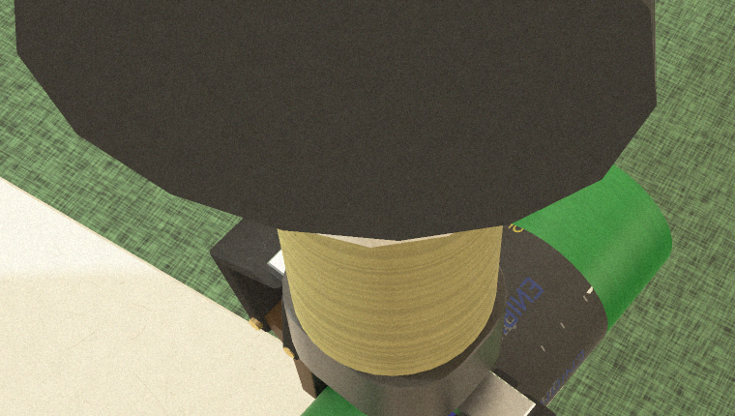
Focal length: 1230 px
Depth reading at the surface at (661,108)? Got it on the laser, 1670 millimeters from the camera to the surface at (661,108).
1670 millimeters.

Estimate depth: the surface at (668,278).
1536 millimeters.

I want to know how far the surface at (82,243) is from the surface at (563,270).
284 millimeters.

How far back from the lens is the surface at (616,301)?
422 millimeters.

